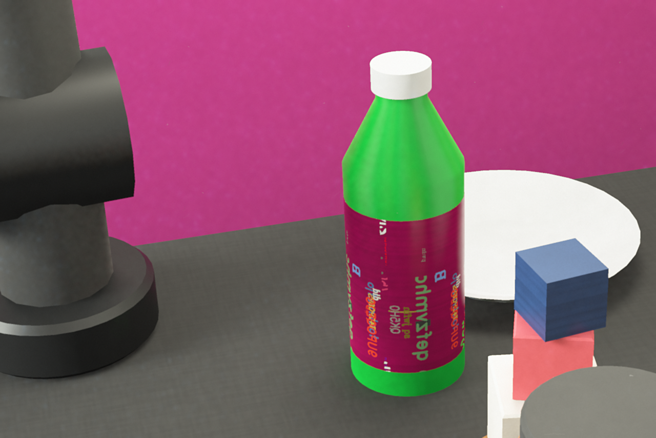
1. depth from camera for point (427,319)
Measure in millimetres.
749 mm from the camera.
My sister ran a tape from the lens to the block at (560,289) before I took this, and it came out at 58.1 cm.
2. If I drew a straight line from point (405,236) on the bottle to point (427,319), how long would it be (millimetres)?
52 mm
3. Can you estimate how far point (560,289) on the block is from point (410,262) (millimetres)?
I get 159 mm.
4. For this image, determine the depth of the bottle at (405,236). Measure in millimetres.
The depth is 724 mm.
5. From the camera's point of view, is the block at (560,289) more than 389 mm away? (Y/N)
Y.
